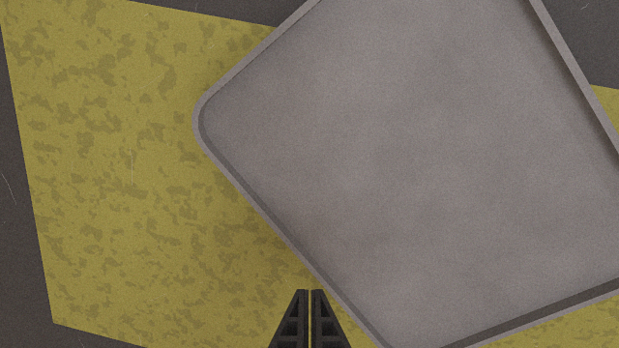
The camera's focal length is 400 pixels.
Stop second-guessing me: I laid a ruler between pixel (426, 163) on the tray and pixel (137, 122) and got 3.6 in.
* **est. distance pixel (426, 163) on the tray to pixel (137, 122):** 3.6 in
